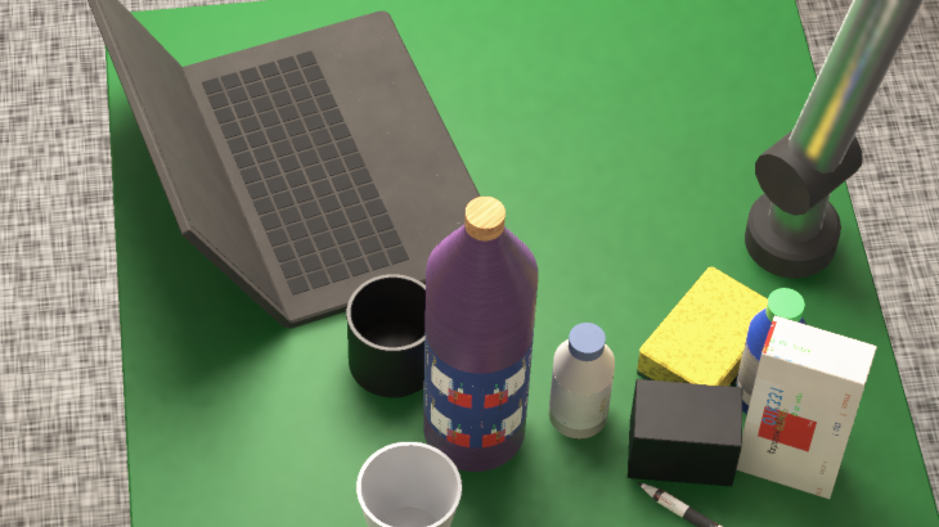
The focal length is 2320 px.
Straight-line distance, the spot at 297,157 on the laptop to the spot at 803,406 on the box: 0.55 m.
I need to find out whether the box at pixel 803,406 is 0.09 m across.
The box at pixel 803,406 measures 0.08 m across.
